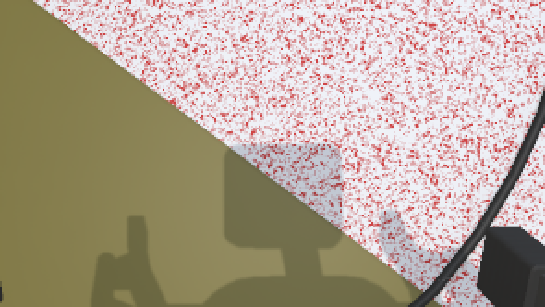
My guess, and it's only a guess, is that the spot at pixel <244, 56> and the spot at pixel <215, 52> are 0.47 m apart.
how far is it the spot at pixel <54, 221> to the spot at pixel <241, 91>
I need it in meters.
0.128 m.
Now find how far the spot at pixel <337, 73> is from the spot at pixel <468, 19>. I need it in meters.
0.074 m.
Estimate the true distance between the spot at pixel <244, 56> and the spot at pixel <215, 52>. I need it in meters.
0.017 m.
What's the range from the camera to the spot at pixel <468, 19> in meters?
0.321 m.
